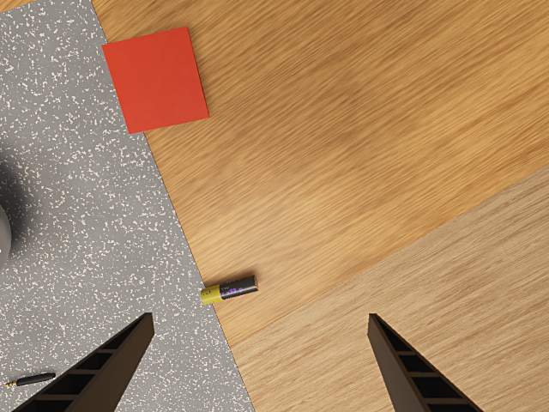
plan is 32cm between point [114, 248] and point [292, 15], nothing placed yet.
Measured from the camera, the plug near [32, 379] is 29cm away.
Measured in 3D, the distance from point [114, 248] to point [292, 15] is 24cm.
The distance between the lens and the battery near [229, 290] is 26cm.
